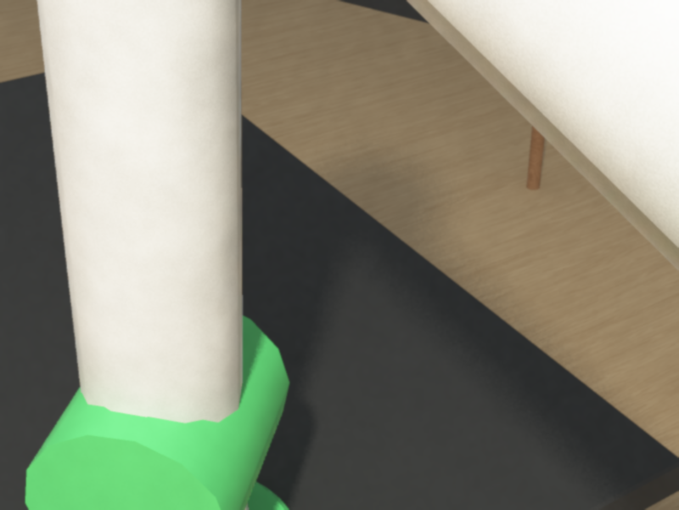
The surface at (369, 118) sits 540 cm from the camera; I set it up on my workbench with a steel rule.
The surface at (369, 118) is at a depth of 540 cm.
